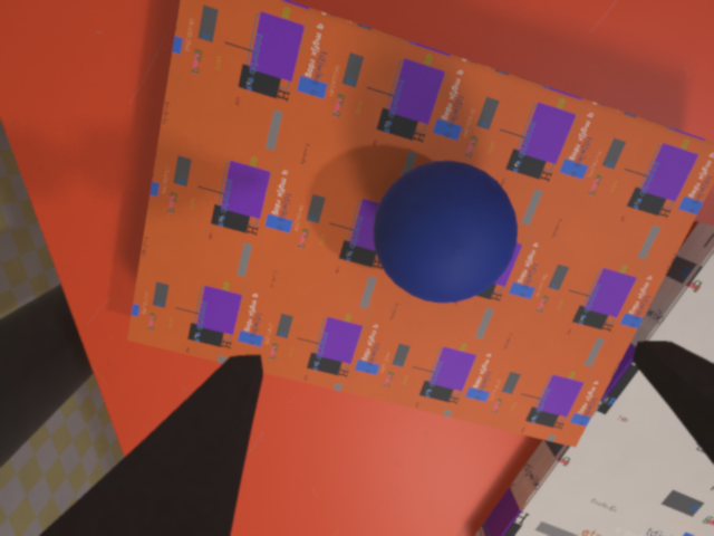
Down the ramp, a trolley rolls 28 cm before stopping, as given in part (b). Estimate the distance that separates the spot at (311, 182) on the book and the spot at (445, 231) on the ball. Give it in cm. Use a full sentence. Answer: Measured point to point, the spot at (311, 182) on the book and the spot at (445, 231) on the ball are 7.5cm apart.
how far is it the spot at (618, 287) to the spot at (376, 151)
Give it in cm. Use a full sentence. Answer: The vector from the spot at (618, 287) to the spot at (376, 151) has a length of 13.7cm.
